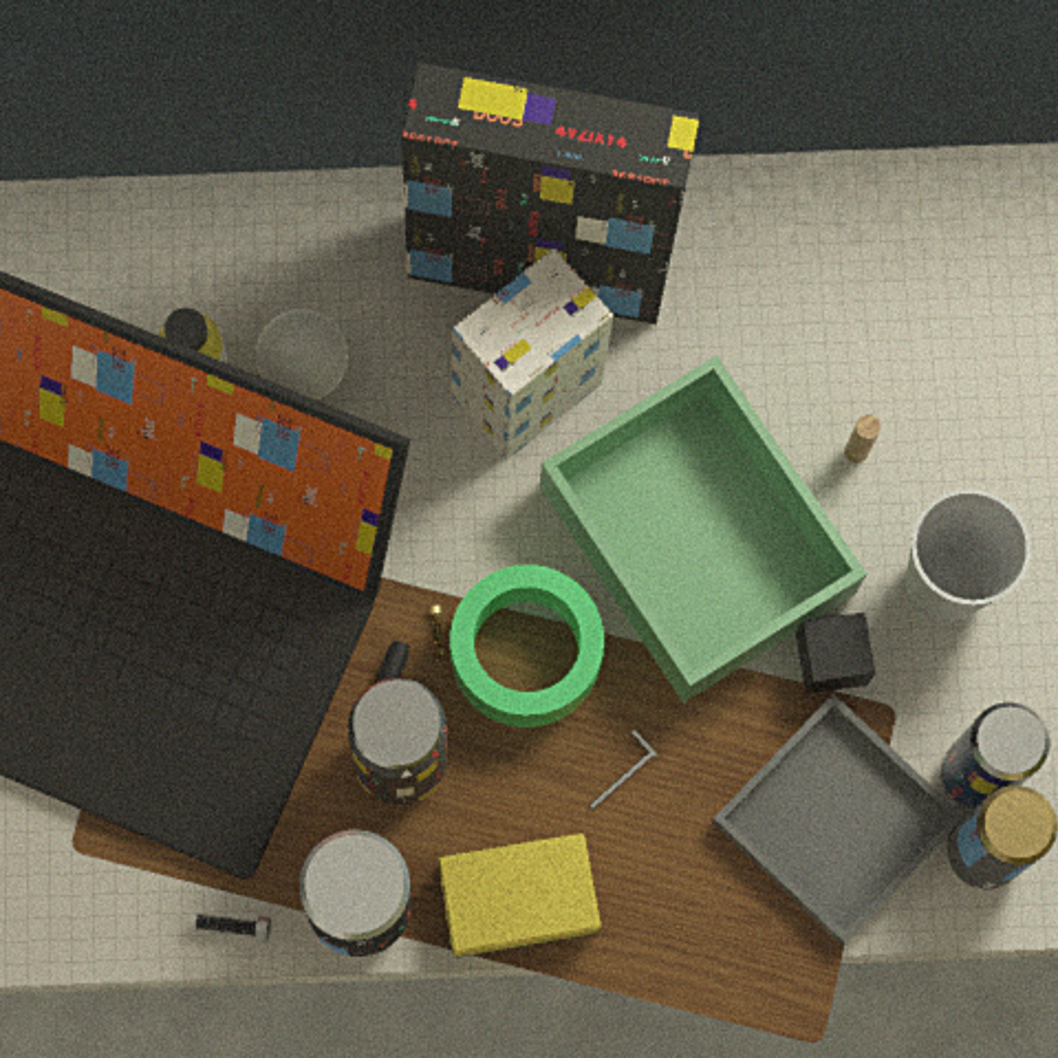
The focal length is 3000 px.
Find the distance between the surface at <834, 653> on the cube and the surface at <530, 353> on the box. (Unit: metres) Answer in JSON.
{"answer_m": 0.31}
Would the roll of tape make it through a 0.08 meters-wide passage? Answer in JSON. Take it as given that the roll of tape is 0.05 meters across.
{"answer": true}
